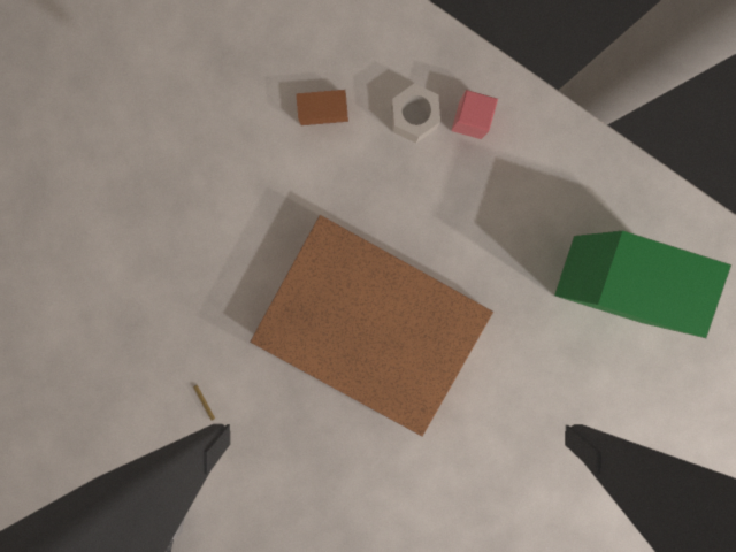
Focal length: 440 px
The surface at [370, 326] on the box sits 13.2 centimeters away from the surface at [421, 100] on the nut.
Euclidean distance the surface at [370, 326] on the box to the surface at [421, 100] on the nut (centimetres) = 13.2
